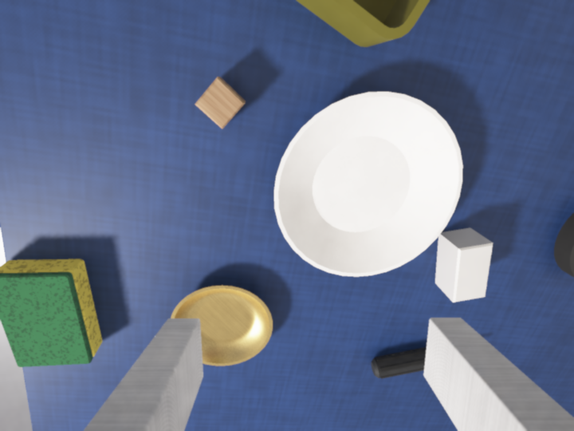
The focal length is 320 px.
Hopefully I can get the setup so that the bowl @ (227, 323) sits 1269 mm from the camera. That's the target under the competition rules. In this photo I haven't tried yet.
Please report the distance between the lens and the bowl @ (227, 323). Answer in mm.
298 mm
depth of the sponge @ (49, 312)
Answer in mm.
249 mm
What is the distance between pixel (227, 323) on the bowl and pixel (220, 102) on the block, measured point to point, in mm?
196 mm
